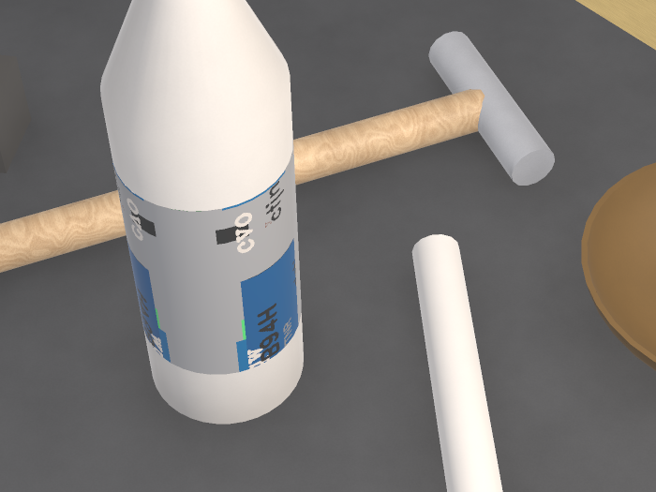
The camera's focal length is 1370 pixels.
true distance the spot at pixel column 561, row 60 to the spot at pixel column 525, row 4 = 5.8 cm
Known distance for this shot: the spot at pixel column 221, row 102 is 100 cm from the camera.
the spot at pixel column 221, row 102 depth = 100 cm
